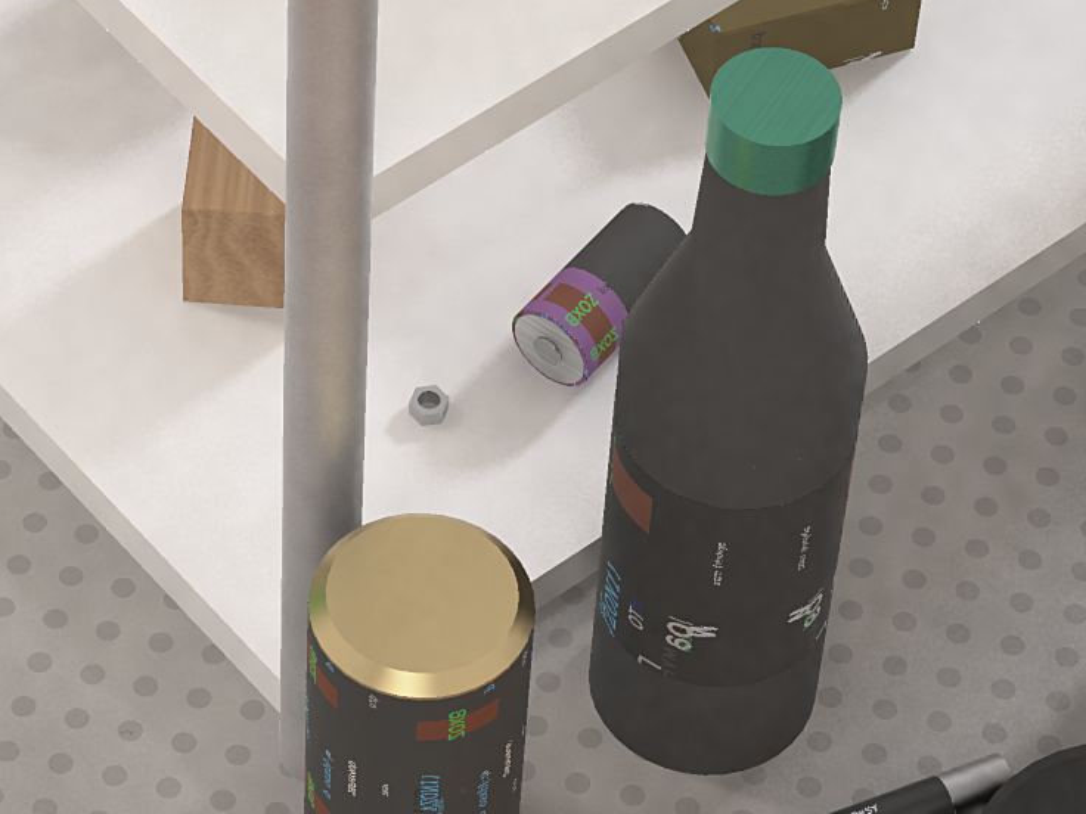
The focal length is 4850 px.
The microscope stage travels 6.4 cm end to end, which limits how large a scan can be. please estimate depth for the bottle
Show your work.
Physical span ≈ 5.9 cm
Opposite edges: (614, 398), (858, 423)
Span in pixels = √((858 - 614)² + (423 - 398)²) = 245 px
Depth = focal length × physical span / span in pixels = 4850 × 5.9 / 245 = 116.8 cm
